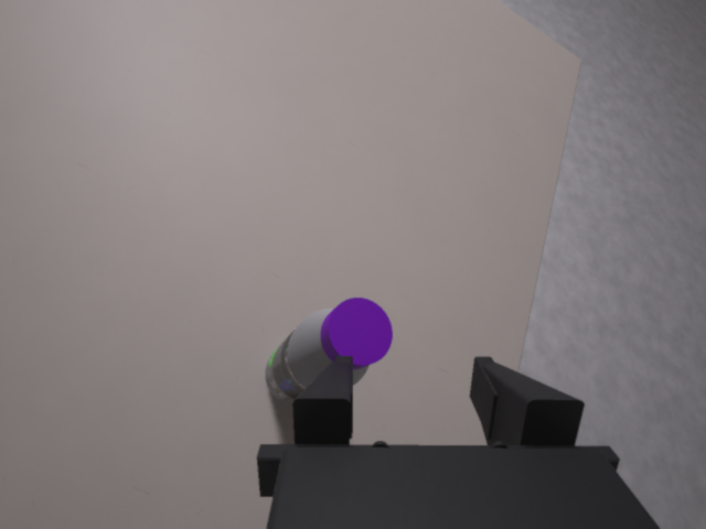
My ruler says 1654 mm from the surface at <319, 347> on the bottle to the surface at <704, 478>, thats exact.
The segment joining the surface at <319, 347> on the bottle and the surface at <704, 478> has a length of 1654 mm.
